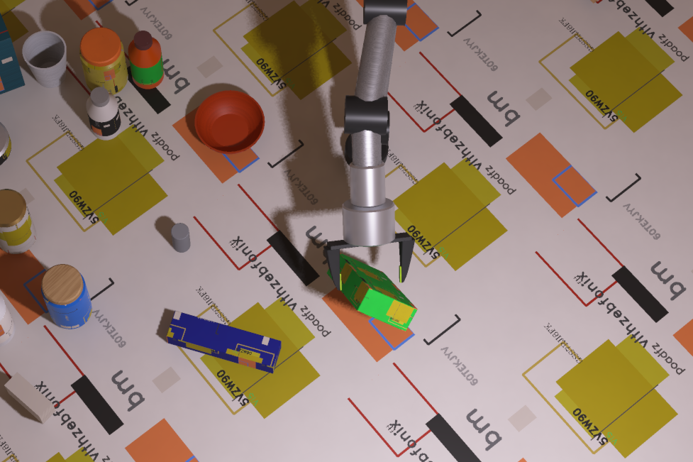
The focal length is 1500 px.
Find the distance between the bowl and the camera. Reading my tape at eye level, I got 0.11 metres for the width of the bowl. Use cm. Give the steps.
Actual span: about 11.0 cm, as given
Edge pixels: (206, 145), (253, 98)
Span in pixels = sqrt((253 - 206)^2 + (145 - 98)^2) = 66 px
Depth = focal length * actual span / span in pixels = 1500 * 11.0 / 66 = 250.0 cm
